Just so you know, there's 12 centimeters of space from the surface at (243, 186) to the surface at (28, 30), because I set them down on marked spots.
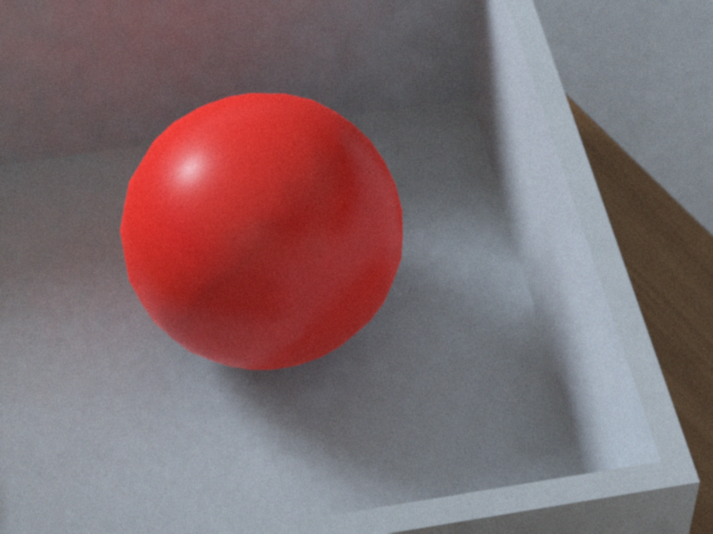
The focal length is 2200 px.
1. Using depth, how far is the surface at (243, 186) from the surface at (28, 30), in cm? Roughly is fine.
You said it's 12 centimeters.
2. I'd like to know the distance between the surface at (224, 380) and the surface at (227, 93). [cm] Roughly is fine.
11 centimeters
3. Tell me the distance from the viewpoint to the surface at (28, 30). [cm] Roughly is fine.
Depth: 74 centimeters.
